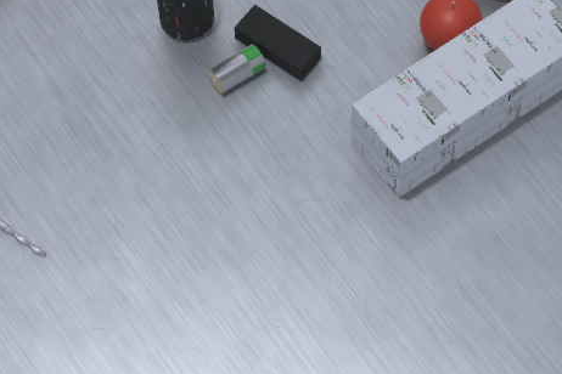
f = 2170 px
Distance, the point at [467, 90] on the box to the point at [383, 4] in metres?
about 0.17 m
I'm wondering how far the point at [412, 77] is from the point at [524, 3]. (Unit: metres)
about 0.13 m
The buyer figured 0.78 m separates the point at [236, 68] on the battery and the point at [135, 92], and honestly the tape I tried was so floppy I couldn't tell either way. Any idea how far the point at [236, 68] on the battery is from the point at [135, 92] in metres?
about 0.1 m
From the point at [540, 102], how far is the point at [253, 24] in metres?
about 0.28 m
